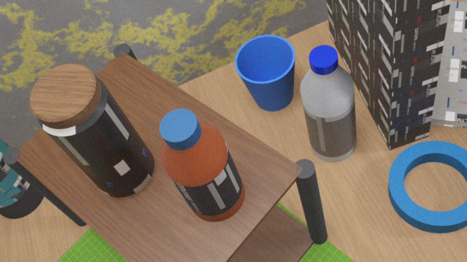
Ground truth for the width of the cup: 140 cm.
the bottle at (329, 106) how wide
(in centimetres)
6 cm.
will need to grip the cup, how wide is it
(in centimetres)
That 140 cm doesn't fit this picture. I'd estimate 7 cm.
